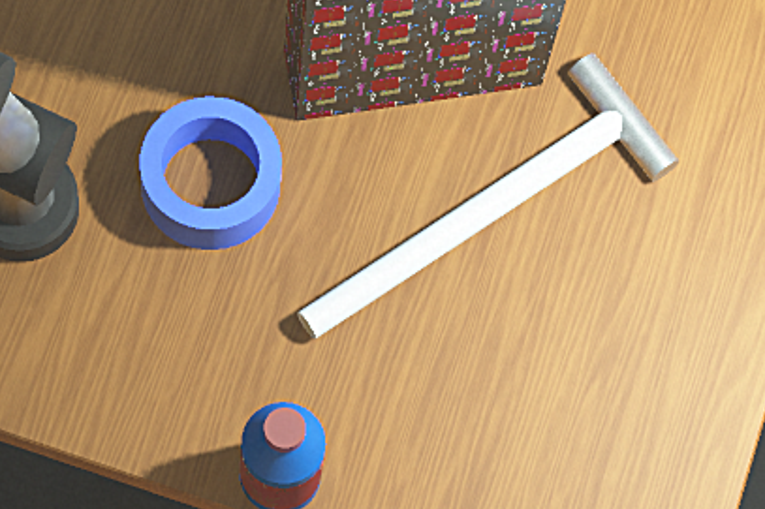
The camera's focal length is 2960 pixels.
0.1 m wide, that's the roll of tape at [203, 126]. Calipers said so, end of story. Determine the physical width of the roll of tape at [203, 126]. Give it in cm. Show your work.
Actual span ≈ 10.0 cm (from the question)
There's nothing to calculate: the width is 10.0 cm.
